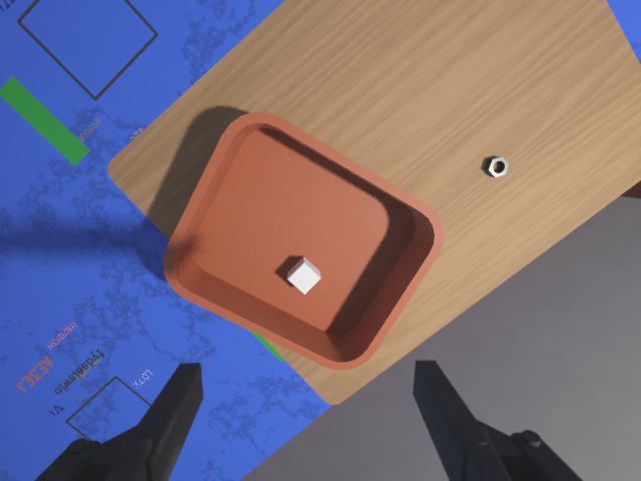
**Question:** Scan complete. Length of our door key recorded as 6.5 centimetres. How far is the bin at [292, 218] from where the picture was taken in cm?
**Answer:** 32.6

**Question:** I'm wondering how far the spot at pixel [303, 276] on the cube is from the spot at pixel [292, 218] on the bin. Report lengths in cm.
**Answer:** 5.2

